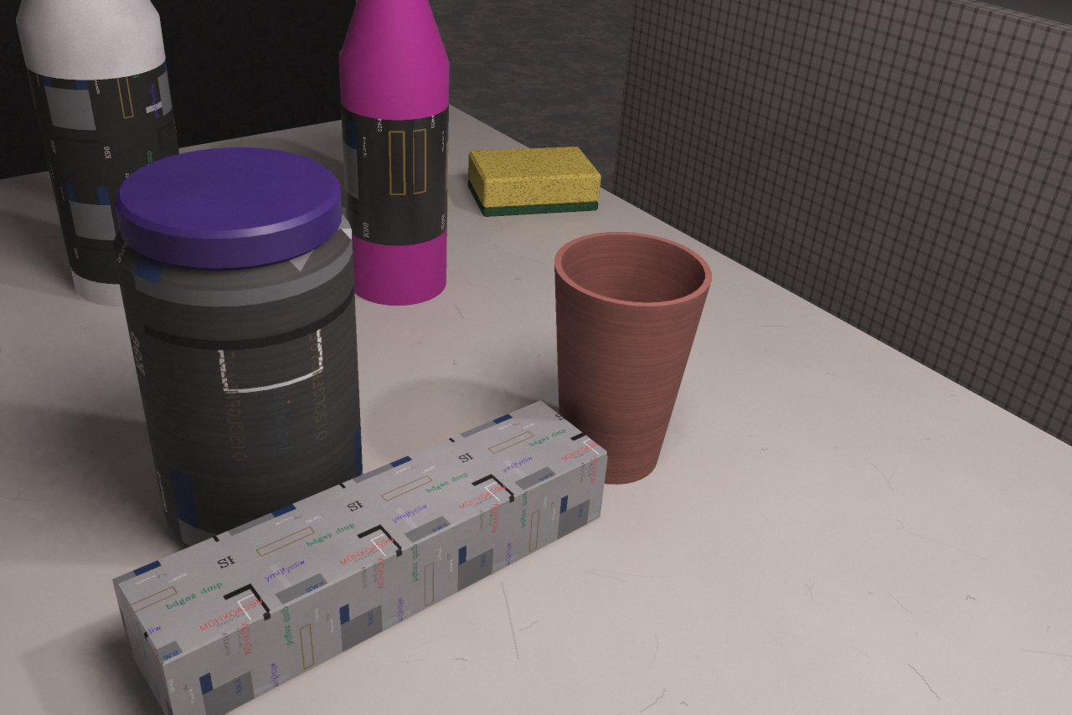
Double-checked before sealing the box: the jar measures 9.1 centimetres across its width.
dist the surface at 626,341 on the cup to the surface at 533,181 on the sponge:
34.5 centimetres
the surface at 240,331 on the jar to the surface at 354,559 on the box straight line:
10.2 centimetres
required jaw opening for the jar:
9.1 centimetres
